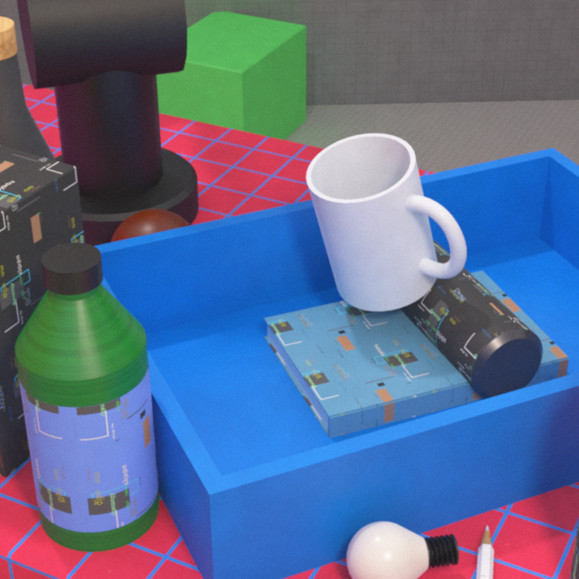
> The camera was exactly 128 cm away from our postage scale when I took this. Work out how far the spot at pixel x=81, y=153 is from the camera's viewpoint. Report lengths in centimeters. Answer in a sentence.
The spot at pixel x=81, y=153 sits 94 cm from the camera.
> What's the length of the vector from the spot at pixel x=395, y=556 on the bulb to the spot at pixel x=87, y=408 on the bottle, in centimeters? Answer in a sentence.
Between the spot at pixel x=395, y=556 on the bulb and the spot at pixel x=87, y=408 on the bottle, the distance is 18 cm.
